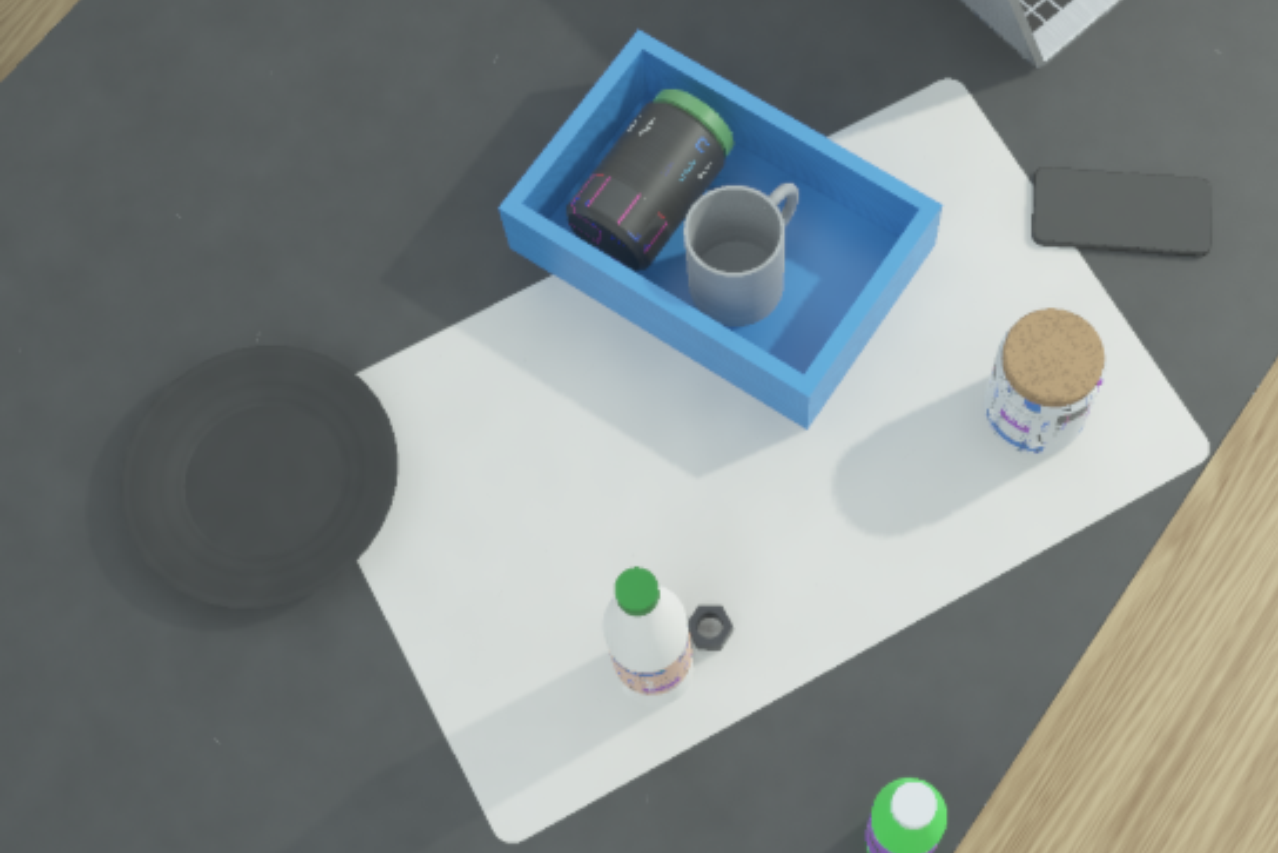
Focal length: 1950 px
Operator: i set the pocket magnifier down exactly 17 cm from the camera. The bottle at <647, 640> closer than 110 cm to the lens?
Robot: no
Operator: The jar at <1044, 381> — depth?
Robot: 147 cm
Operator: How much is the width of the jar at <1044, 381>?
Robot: 8 cm
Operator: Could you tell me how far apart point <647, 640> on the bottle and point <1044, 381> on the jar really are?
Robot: 37 cm
